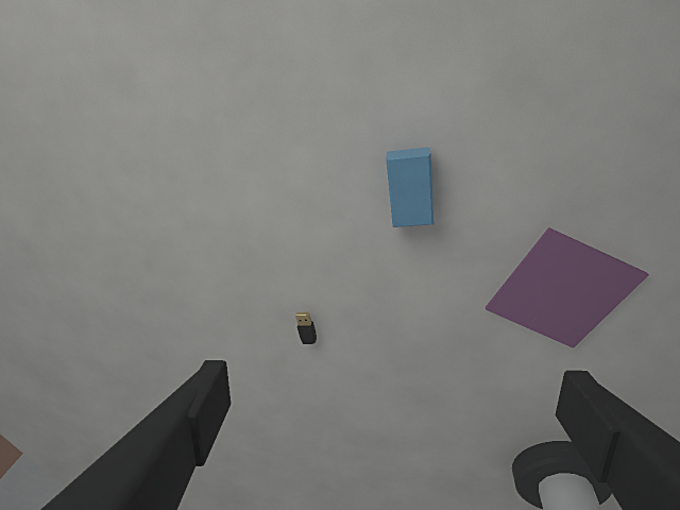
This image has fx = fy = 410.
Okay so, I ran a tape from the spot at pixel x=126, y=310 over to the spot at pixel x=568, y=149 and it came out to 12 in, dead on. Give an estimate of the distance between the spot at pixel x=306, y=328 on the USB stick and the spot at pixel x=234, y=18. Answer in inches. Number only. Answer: 7.2
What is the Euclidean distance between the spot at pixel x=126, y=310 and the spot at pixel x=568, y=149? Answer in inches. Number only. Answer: 12
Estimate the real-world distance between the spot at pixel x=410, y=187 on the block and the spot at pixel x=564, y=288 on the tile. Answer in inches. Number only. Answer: 4.4
